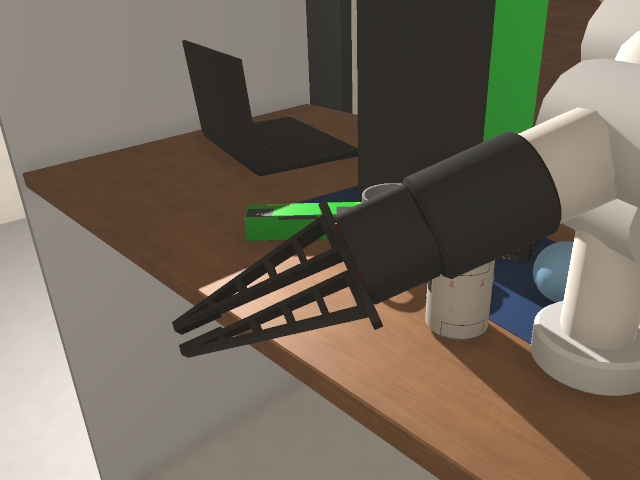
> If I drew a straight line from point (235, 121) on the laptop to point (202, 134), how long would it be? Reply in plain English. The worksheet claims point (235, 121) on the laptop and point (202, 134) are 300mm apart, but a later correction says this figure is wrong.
Close to 277mm.
